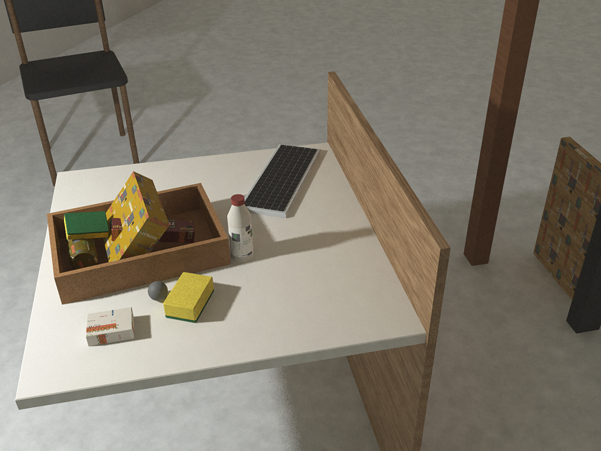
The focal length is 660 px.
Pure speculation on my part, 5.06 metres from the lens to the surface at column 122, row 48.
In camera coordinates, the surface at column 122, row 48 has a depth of 4.54 metres.
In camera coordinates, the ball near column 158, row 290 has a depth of 1.4 metres.
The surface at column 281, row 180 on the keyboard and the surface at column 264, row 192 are 0.07 metres apart.
